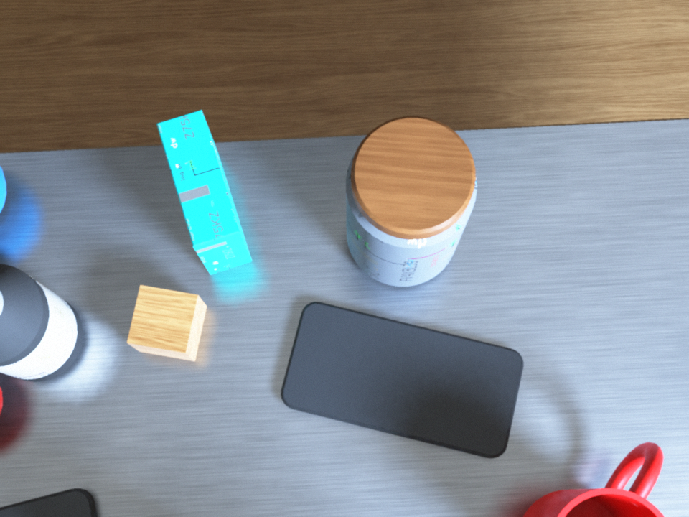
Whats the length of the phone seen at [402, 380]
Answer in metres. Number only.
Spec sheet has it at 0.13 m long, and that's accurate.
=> 0.13
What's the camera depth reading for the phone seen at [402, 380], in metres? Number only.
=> 0.547
